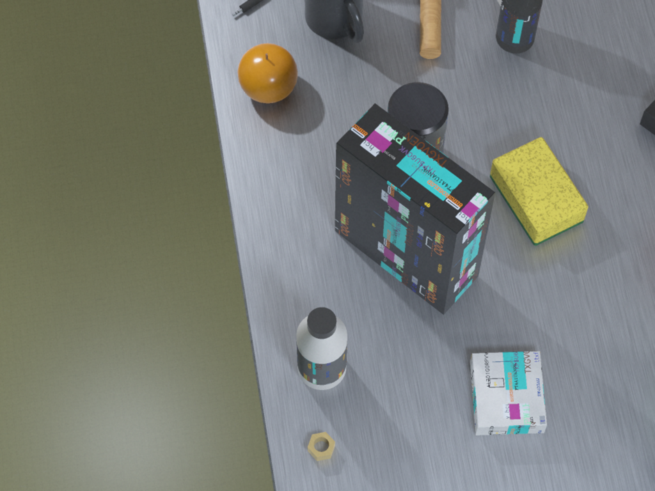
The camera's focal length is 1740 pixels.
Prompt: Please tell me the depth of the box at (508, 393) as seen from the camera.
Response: Approximately 6 feet.

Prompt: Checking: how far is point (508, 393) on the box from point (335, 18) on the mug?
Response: I'd say 1.6 feet.

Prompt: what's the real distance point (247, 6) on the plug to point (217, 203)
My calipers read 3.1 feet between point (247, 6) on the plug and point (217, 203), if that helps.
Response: 3.1 feet, as you mentioned.

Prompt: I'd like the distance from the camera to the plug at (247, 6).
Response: The camera is 6.7 feet from the plug at (247, 6).

